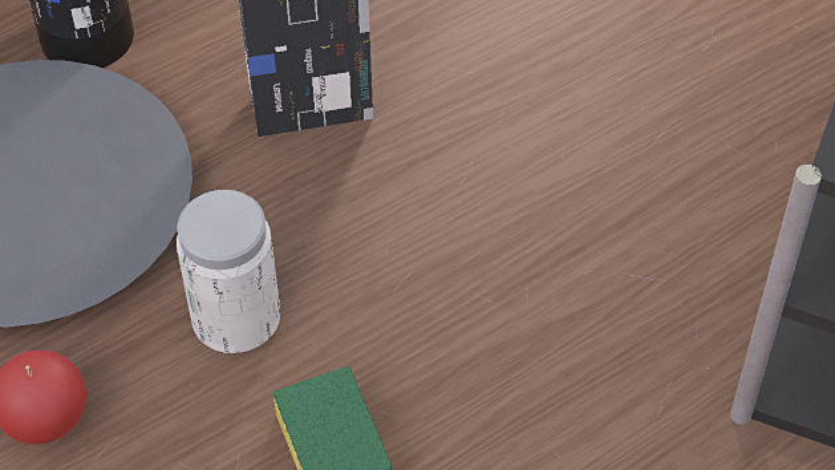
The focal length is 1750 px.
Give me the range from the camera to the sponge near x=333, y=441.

118.7 centimeters

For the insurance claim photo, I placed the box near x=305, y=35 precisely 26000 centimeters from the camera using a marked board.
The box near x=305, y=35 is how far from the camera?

I think there's been a mix-up: it looks like 130.6 centimeters, not 26000 centimeters.

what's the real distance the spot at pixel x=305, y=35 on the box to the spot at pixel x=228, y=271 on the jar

21.1 centimeters

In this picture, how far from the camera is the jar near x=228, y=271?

118.1 centimeters

